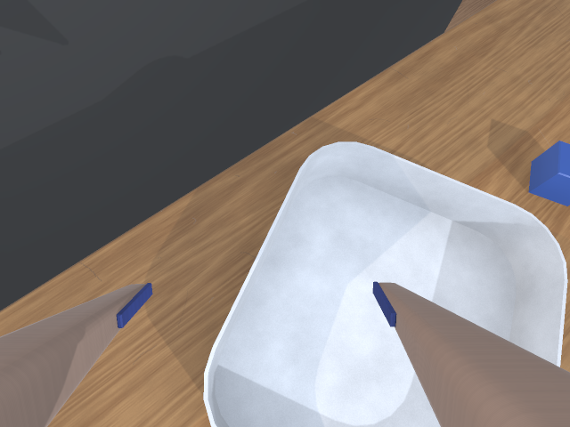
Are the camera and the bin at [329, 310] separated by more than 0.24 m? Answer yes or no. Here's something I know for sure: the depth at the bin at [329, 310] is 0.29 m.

Yes

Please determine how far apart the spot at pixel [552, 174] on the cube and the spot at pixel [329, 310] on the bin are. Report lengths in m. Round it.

It comes to 0.24 m.

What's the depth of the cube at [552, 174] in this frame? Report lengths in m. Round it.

That's 0.33 m.

